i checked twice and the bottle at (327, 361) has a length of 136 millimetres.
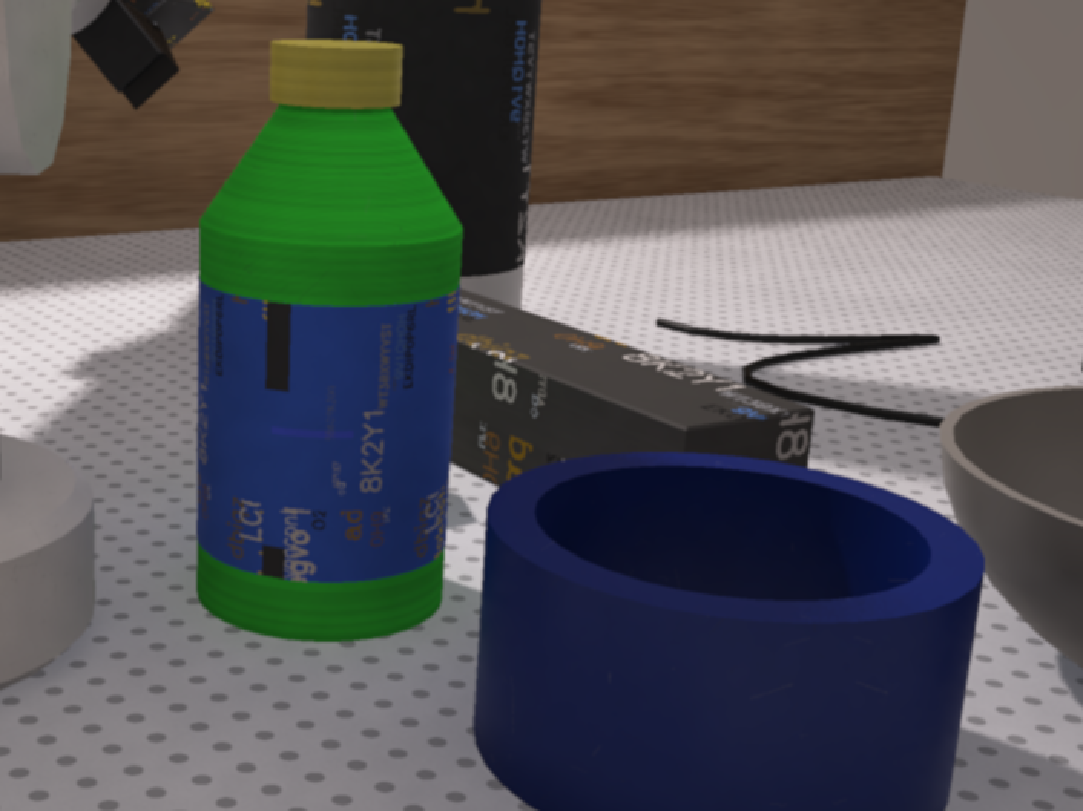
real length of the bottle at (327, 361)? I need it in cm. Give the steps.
Real size = 13.6 cm (your figure)
No estimate is needed, so the answer is 13.6 cm.
